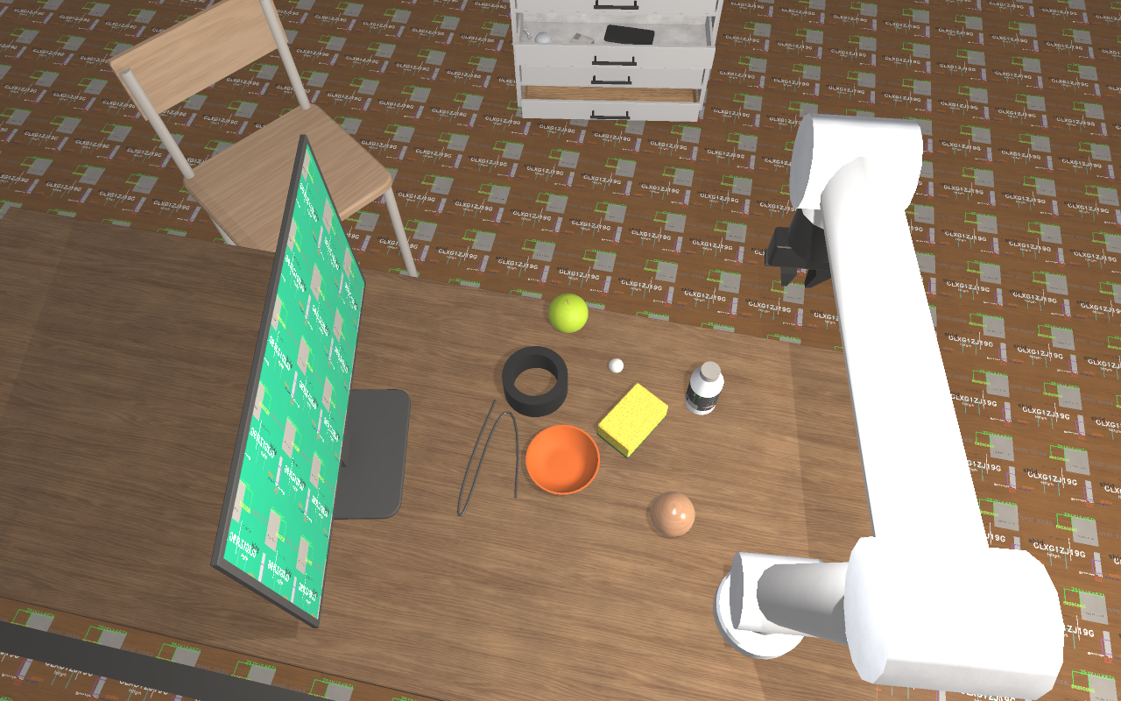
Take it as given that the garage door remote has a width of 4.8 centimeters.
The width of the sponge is 6.9 centimeters.
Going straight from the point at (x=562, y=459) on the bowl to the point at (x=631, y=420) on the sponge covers 12.7 centimeters.
